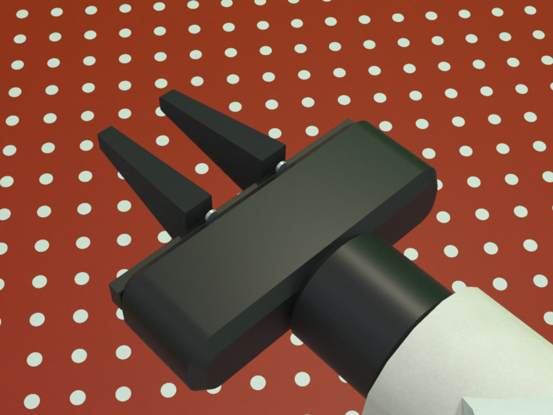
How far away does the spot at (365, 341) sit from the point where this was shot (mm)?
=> 274
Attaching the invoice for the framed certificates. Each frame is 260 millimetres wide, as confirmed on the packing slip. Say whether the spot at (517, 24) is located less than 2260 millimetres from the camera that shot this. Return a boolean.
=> True
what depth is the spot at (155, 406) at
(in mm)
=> 1096
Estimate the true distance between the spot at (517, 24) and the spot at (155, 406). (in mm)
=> 855
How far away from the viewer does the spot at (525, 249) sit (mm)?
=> 1224
